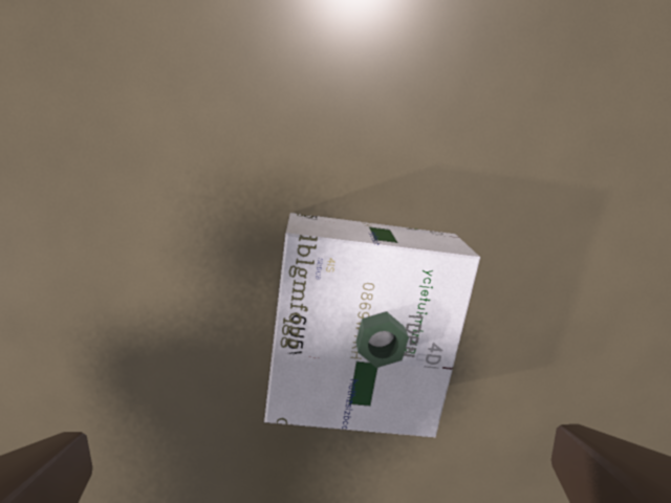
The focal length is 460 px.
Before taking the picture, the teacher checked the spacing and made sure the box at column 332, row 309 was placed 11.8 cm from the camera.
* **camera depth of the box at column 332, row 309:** 11.8 cm
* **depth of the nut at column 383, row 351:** 11.9 cm
